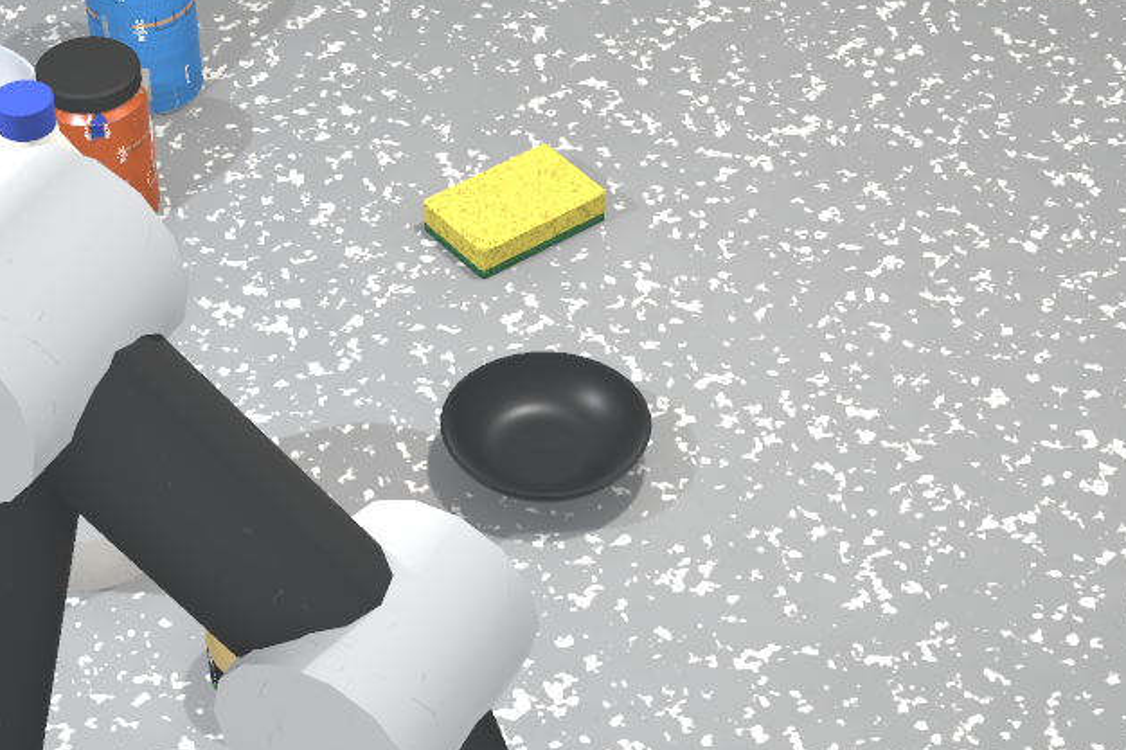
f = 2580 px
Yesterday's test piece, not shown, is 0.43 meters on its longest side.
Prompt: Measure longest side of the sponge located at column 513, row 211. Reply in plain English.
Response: Around 0.11 meters, longest side.

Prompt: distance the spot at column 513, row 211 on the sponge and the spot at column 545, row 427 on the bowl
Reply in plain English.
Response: About 0.18 meters.

